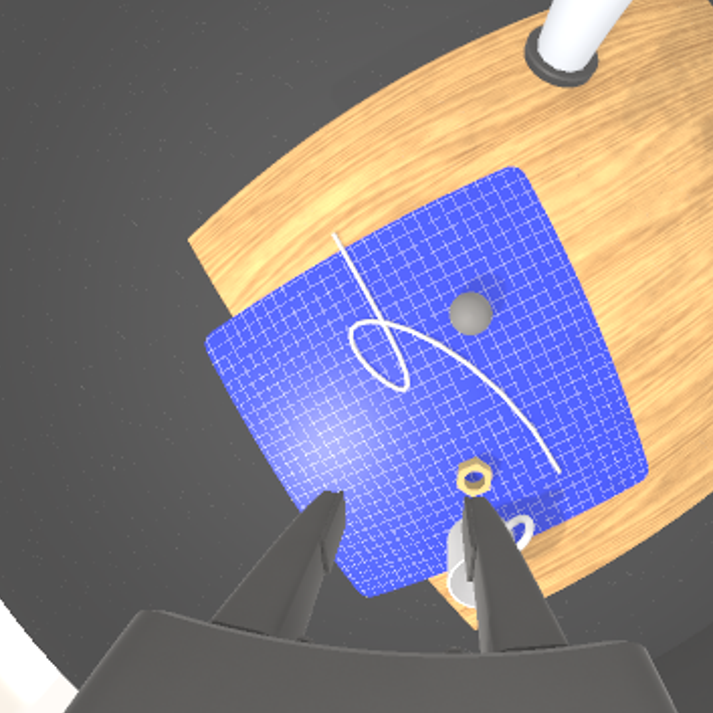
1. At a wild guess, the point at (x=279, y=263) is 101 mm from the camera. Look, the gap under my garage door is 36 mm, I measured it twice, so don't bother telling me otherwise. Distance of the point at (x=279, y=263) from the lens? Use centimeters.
46.8 centimetres
